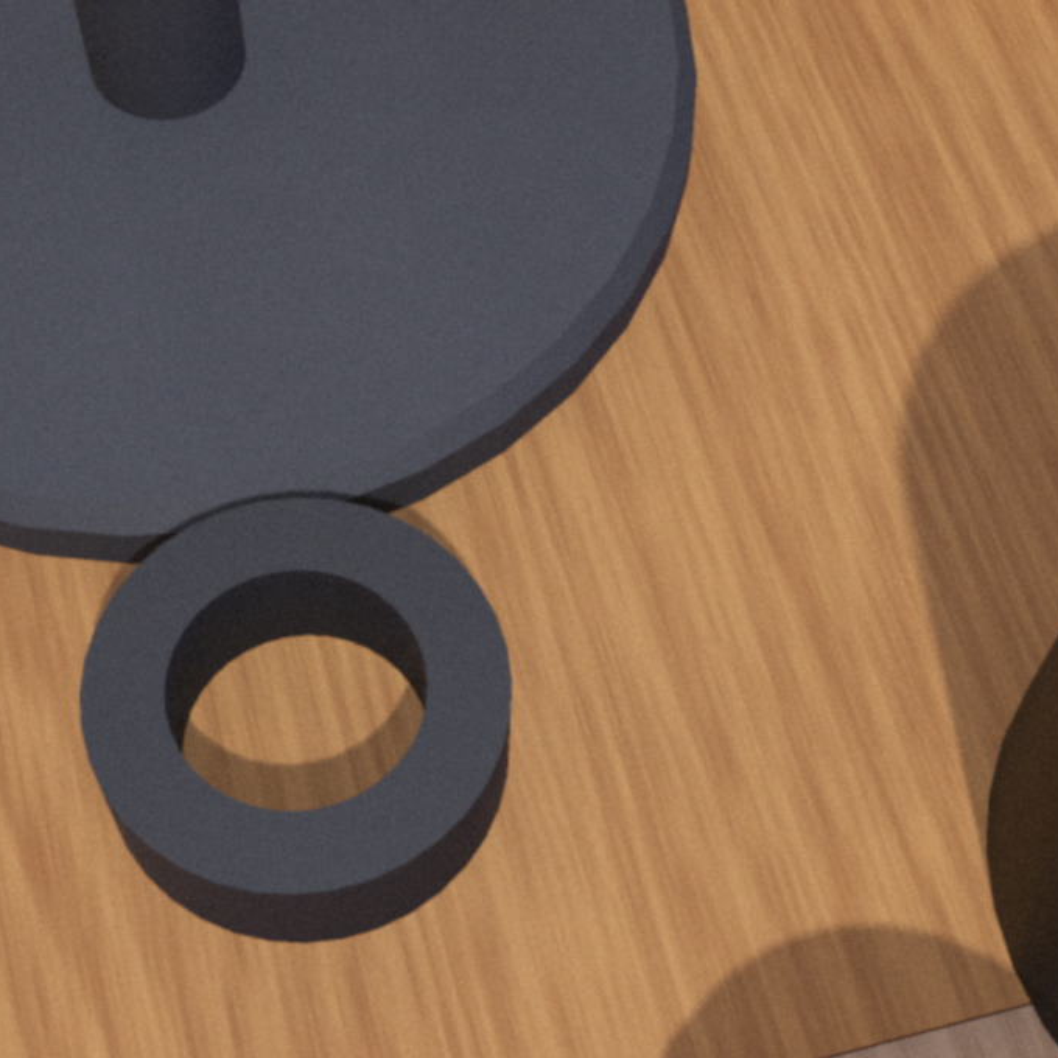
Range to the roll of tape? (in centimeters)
27.1 centimeters
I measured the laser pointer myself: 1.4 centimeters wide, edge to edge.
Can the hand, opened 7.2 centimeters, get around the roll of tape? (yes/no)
yes
